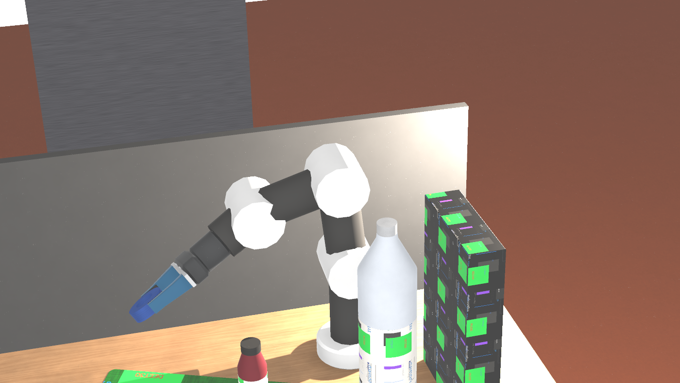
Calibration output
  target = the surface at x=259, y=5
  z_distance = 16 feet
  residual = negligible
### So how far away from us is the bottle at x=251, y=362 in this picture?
4.6 feet

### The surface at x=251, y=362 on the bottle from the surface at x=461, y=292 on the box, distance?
0.9 feet

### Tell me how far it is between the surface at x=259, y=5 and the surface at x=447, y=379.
11.7 feet

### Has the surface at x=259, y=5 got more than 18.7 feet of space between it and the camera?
No

